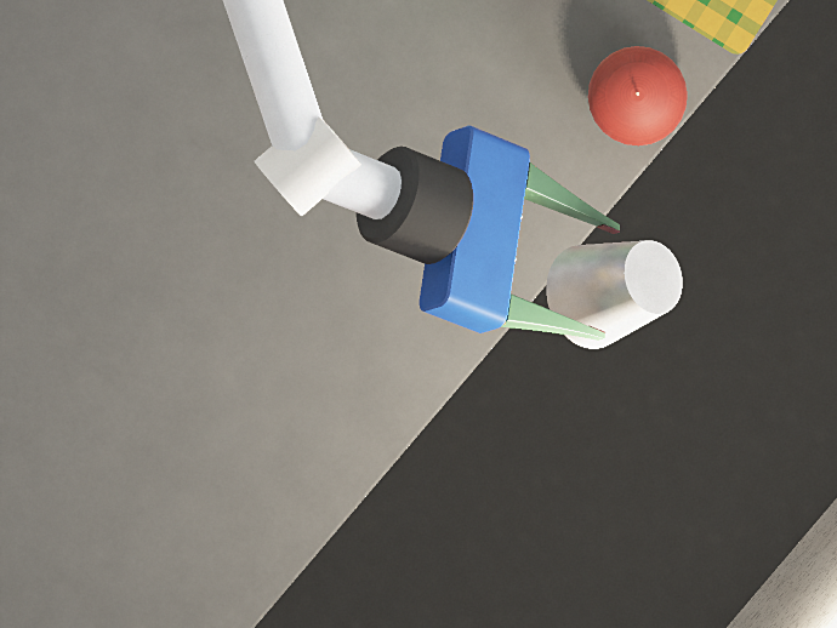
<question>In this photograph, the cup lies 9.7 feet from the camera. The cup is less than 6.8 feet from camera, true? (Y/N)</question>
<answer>N.</answer>
